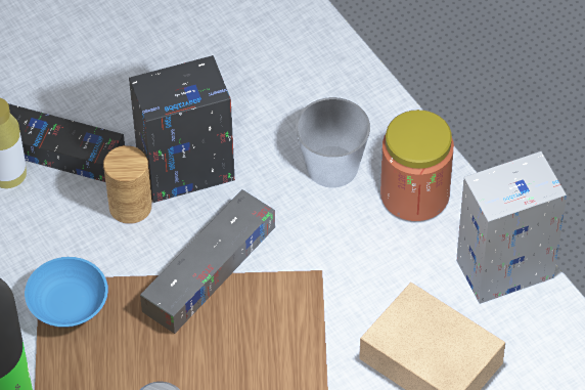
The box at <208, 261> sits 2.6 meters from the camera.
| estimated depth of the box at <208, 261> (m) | 2.6 |
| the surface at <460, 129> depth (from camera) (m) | 3.87 |
